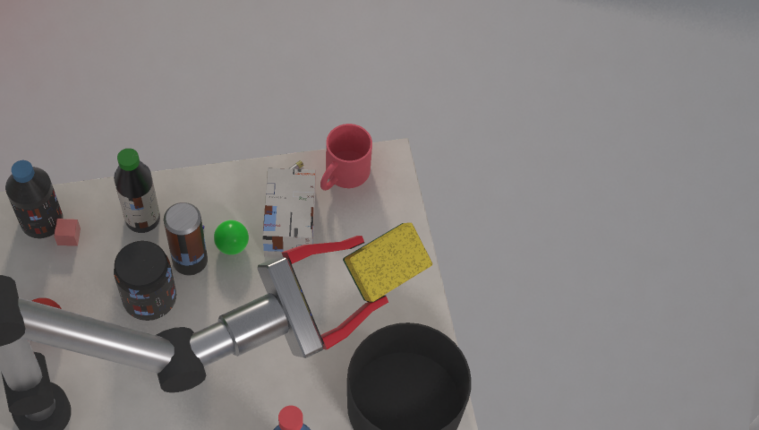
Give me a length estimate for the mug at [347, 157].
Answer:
The span of the mug at [347, 157] along its longest direction is 0.1 m.
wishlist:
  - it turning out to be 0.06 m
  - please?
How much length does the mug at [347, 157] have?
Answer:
The true length of the mug at [347, 157], not its pixel size, is 0.1 m.
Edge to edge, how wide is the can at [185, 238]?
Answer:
Edge to edge, the can at [185, 238] spans 0.05 m.
